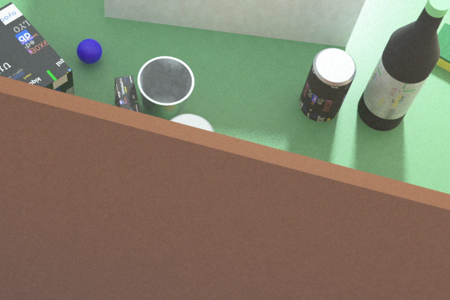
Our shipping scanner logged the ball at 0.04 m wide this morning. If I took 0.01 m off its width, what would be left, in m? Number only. 0.03
